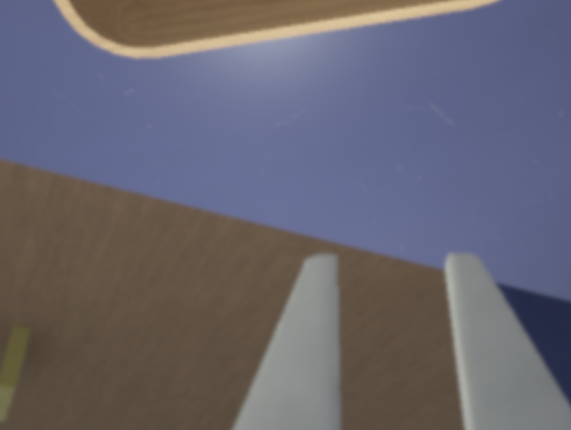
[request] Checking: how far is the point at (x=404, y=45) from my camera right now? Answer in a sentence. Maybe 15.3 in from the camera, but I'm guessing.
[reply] The point at (x=404, y=45) sits 18.7 in from the camera.
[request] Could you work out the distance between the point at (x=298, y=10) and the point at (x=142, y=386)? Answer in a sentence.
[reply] The vector from the point at (x=298, y=10) to the point at (x=142, y=386) has a length of 101.7 in.
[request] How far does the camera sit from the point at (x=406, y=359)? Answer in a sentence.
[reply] Measured from the camera, the point at (x=406, y=359) is 99.6 in away.
